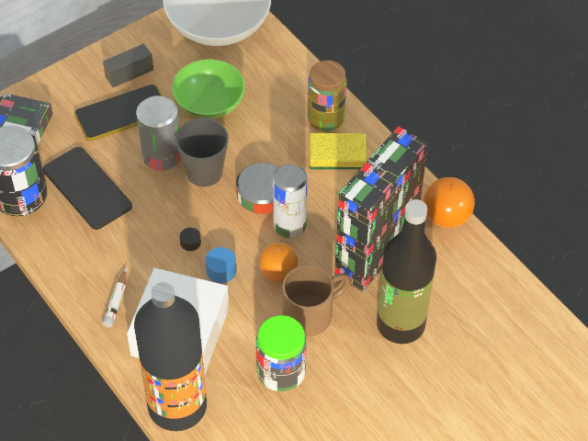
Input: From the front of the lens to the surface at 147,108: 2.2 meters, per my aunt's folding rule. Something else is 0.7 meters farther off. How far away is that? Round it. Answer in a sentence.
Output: That would be 2.9 meters.
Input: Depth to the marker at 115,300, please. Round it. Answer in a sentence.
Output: That's 2.1 meters.
